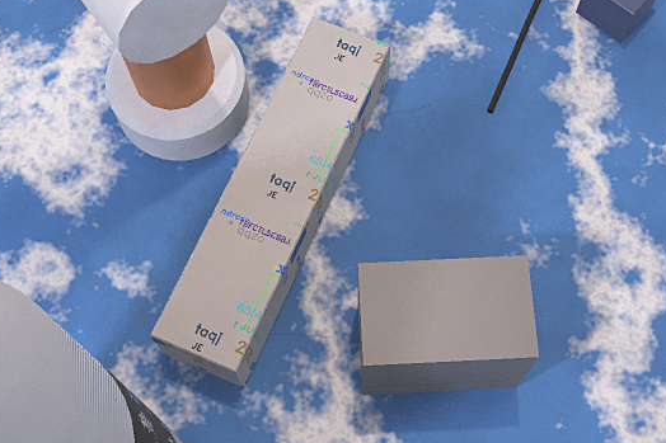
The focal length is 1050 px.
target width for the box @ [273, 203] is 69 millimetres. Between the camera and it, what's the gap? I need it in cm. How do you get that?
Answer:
Real size ≈ 5.0 cm
Opposite edges: (230, 177), (320, 219)
Size in pixels = √((320 - 230)² + (219 - 177)²) = 99 px
Depth = focal length · real size / size in pixels = 1050 · 5.0 / 99 = 53.0 cm
